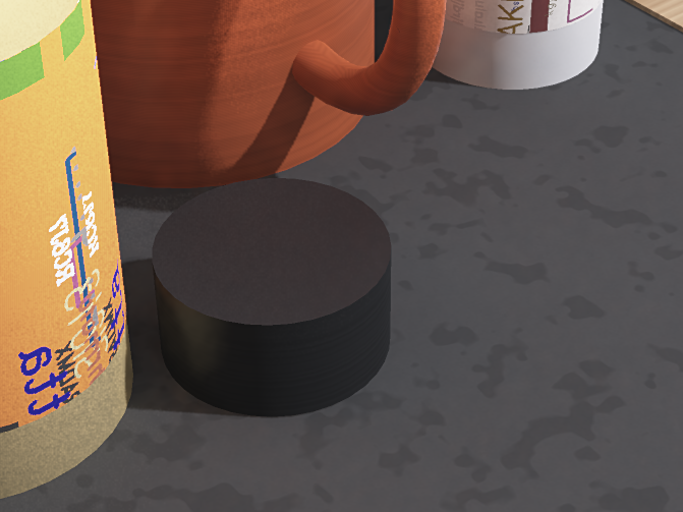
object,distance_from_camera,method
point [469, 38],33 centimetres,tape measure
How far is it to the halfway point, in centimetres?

16.5

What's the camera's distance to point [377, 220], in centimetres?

26.9

